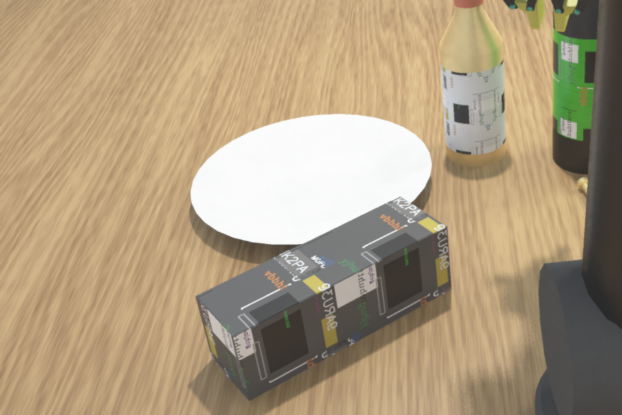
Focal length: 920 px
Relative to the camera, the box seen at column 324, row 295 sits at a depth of 73.8 centimeters.
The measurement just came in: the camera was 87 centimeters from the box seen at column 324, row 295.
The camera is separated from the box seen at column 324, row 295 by 87 centimeters.
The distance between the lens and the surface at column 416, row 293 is 94 centimeters.
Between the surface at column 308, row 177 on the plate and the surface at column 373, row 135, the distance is 11.4 centimeters.
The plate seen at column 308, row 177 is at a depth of 119.1 centimeters.
